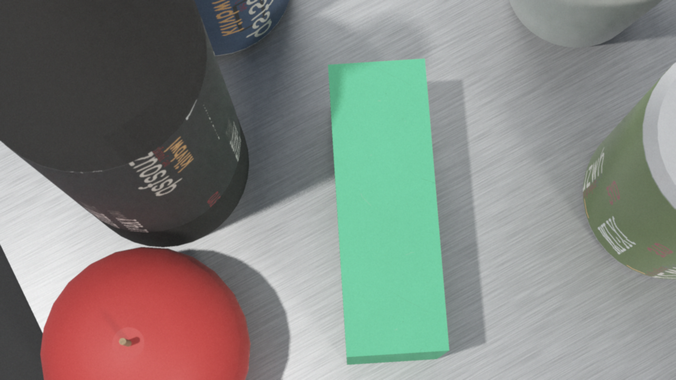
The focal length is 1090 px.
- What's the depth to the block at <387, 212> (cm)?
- about 43 cm
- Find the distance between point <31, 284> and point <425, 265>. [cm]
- about 18 cm
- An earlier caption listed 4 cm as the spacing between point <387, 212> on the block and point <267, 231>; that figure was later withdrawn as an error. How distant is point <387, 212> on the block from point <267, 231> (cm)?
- about 8 cm
